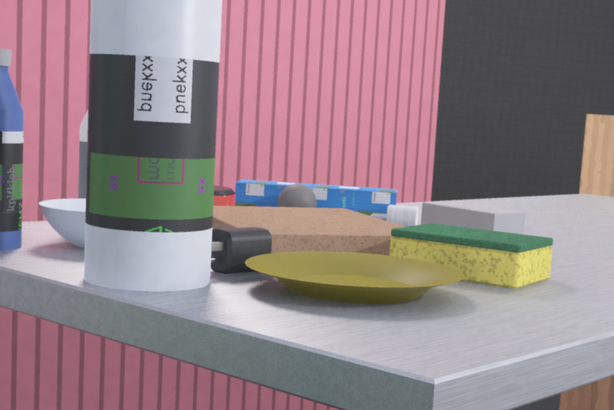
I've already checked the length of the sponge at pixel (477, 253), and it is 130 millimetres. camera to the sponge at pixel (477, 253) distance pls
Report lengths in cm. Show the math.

Physical span = 13.0 cm (as stated)
Edges: (390, 245), (550, 265)
Span in the image = sqrt((550 - 390)^2 + (265 - 245)^2) = 161 px
Focal length ≈ 1070 px
Depth = focal length * physical span / span in the image = 1070 * 13.0 / 161 = 86.4 cm
